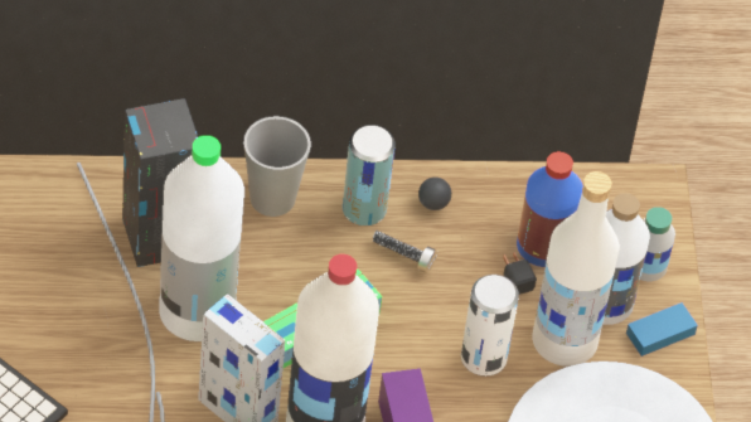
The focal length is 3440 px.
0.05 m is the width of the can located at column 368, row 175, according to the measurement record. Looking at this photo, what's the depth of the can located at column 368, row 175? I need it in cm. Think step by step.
Real size ≈ 5.0 cm (your figure)
Opposite edges: (345, 172), (390, 178)
Apparent size = √((390 - 345)² + (178 - 172)²) = 45 px
Distance = focal length × real size / apparent size = 3440 × 5.0 / 45 = 382.2 cm
